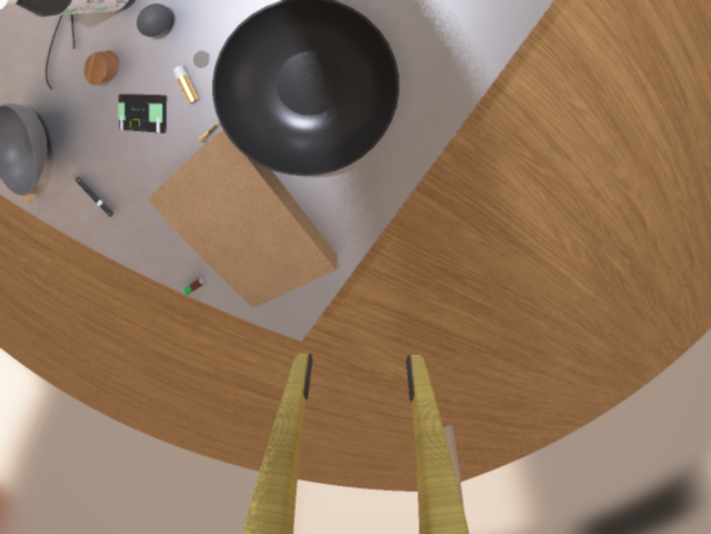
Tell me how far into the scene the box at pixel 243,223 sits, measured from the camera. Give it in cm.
roughly 39.3 cm
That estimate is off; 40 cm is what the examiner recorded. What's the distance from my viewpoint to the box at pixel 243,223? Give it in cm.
40 cm
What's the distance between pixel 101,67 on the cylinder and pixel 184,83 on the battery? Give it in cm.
roughly 13.4 cm
